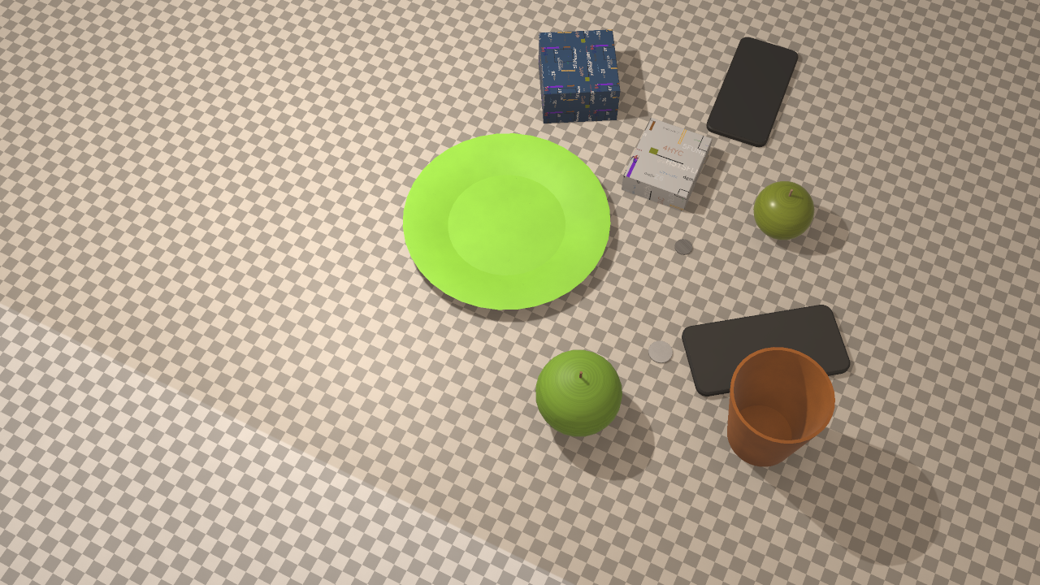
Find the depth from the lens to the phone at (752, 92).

123.1 cm

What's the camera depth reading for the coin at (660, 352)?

108.5 cm

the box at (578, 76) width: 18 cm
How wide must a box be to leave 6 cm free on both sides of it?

30 cm

